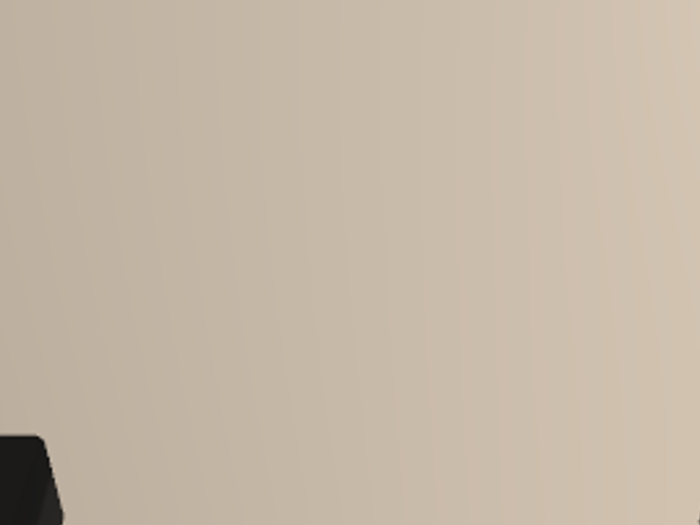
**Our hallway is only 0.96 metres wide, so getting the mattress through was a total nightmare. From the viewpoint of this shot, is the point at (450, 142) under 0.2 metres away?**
Nope

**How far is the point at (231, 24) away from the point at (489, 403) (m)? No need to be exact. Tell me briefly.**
Looks like 0.14 metres.

